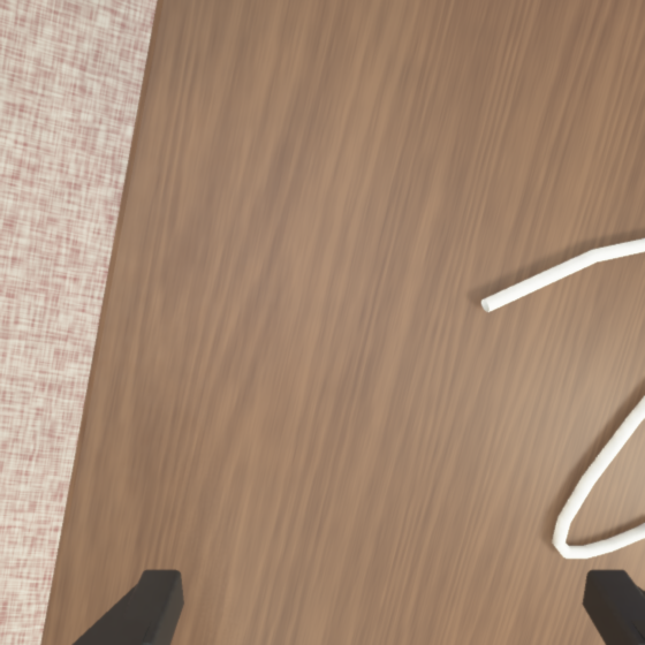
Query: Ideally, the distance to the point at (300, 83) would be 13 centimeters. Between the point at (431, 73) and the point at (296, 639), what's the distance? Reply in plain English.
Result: Roughly 22.3 centimeters.
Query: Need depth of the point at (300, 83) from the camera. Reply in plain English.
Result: I'd say 17.6 centimeters.
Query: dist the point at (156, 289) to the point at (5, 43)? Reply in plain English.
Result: Roughly 101.9 centimeters.
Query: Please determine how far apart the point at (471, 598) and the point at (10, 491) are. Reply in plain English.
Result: 110.1 centimeters
